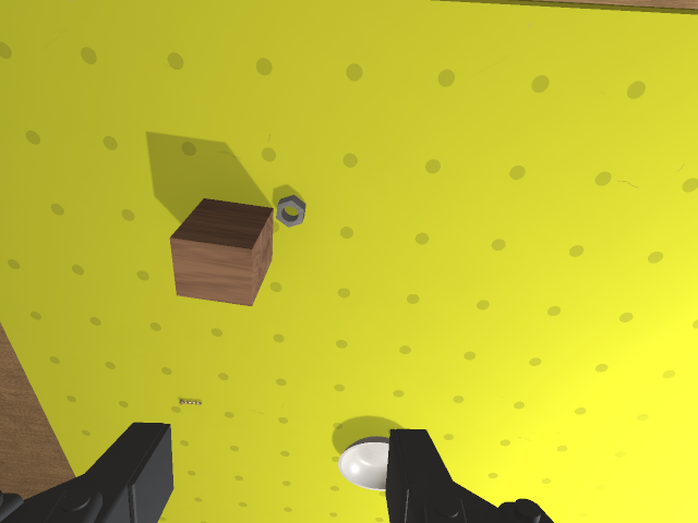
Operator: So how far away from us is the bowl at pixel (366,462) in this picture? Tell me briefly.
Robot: Roughly 18.9 in from the viewpoint.
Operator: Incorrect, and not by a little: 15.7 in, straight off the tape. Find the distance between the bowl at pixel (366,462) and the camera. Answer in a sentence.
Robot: The camera is 15.7 in from the bowl at pixel (366,462).
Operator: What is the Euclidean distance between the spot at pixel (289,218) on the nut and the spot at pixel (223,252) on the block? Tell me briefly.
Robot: Straight line: 2.1 in.
